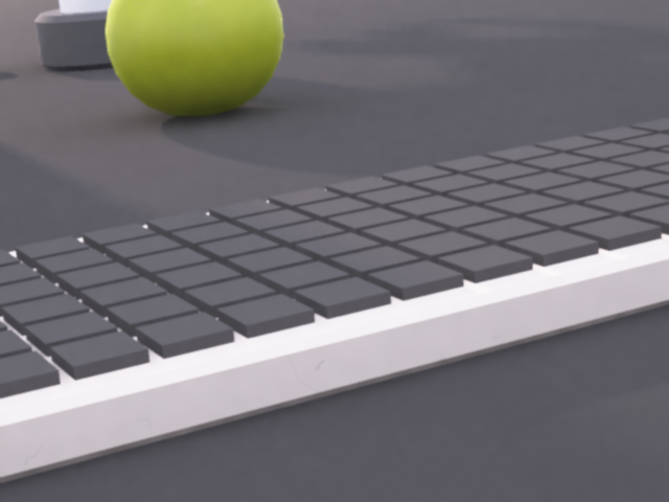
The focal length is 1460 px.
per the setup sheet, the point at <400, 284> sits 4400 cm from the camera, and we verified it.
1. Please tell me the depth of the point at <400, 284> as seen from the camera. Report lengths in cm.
That 4400 cm doesn't fit this picture. I'd estimate 32.7 cm.
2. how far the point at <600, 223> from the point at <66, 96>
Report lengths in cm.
Around 49.7 cm.
